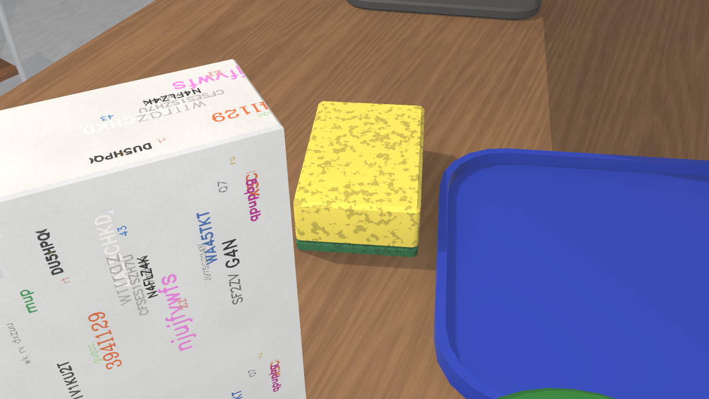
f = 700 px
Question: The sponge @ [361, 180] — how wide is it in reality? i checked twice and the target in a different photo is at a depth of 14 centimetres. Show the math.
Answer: Distance from the camera ≈ 36.5 cm
Edges: (300, 175), (421, 181)
Span in pixels = sqrt((421 - 300)^2 + (181 - 175)^2) = 121 px
True span = distance from the camera * span in pixels / focal length = 36.5 * 121 / 700 = 6.3 cm
